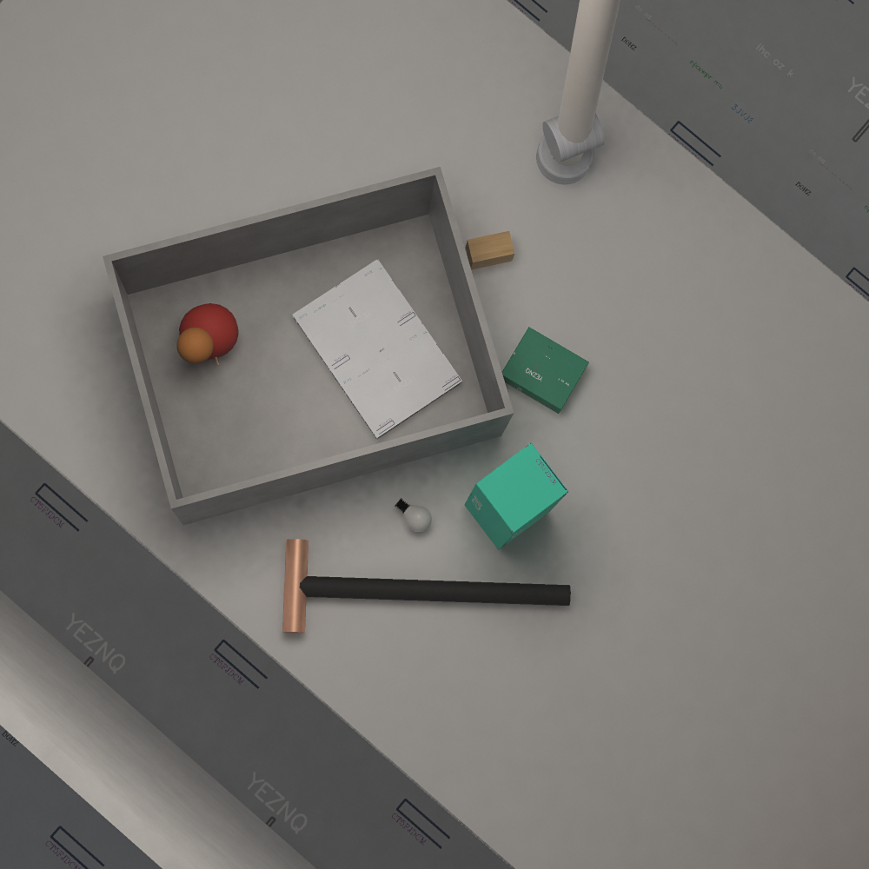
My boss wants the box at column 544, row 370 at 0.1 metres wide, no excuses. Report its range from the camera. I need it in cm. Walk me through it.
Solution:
True size ~ 8.4 cm
Opposite edges: (514, 352), (574, 388)
Size in pixels = sqrt((574 - 514)**2 + (388 - 352)**2) = 70 px
Focal length ~ 1890 px
Distance from the camera = focal length * true size / size in pixels = 1890 * 8.4 / 70 = 226.8 cm
